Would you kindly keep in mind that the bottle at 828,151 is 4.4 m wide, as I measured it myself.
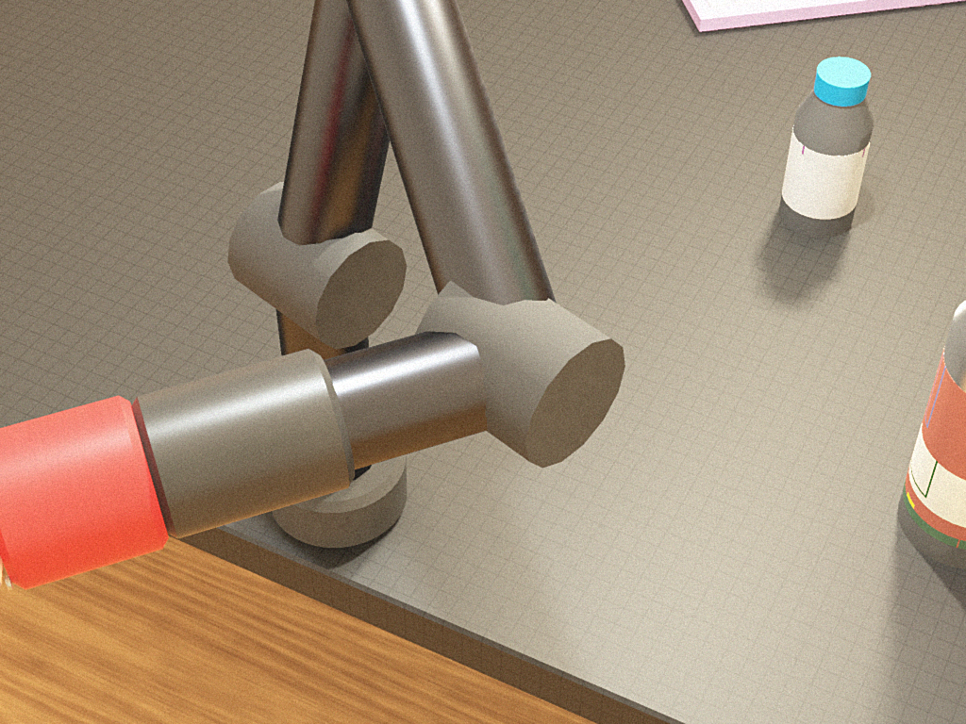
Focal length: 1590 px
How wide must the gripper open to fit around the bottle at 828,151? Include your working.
4.4 m can't be right, so I'll go by the picture.
Depth: about 93.2 cm
Edges: (791, 139), (866, 155)
Apparent span = sqrt((866 - 791)^2 + (155 - 139)^2) = 77 px
Actual span = depth * apparent span / focal length = 93.2 * 77 / 1590 = 4.5 cm
